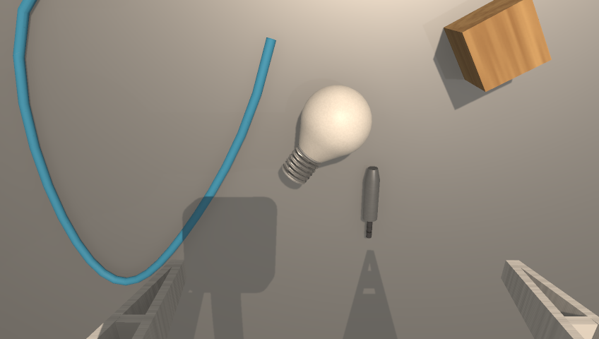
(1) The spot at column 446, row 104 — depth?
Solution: About 21.9 cm from the camera.
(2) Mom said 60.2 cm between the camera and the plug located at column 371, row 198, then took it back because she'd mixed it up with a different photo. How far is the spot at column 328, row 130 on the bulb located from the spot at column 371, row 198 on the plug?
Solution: Roughly 6.3 cm in a straight line.
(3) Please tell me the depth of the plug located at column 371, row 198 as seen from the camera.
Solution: Approximately 23.5 cm.
